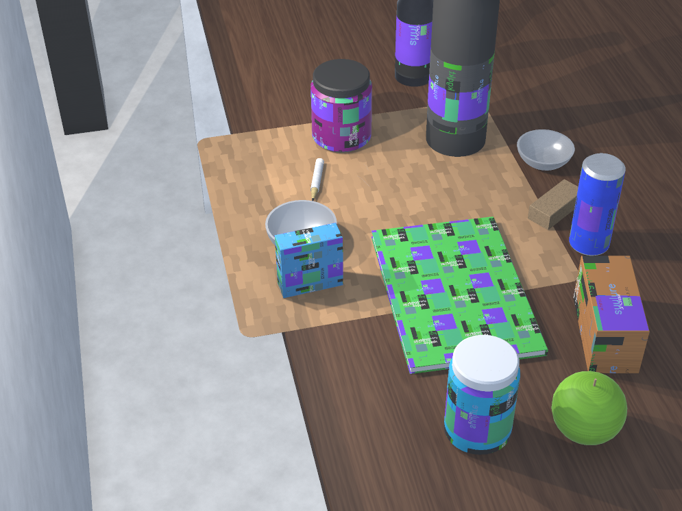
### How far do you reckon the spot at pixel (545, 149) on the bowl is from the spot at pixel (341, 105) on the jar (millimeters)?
About 306 mm.

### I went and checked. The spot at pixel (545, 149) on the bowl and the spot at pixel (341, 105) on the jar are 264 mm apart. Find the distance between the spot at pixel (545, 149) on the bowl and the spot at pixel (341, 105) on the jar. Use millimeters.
264 mm.

